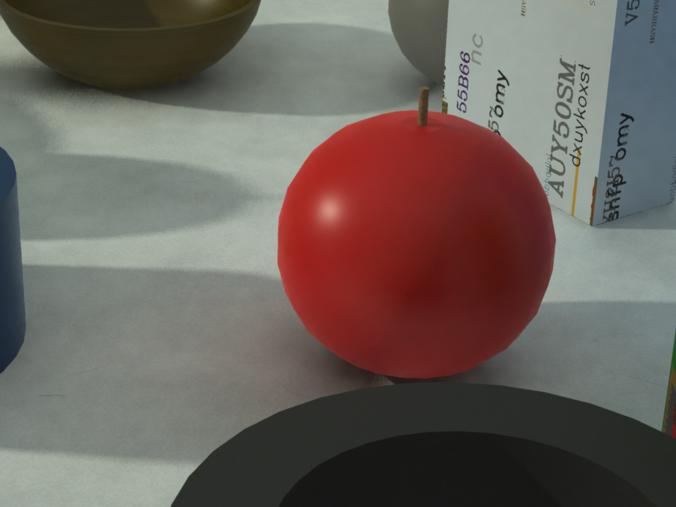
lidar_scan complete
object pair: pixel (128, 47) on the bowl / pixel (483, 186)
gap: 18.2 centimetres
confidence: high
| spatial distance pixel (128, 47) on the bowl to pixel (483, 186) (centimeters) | 18.2 |
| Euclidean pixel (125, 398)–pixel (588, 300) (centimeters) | 11.6 |
